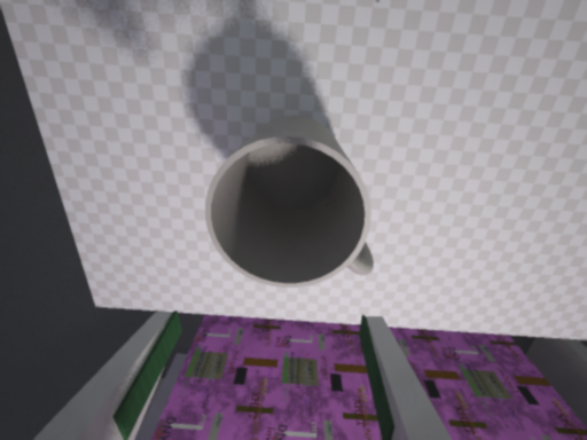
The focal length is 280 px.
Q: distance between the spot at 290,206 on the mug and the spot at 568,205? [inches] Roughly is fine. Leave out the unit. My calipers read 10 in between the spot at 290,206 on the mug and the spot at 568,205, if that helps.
10
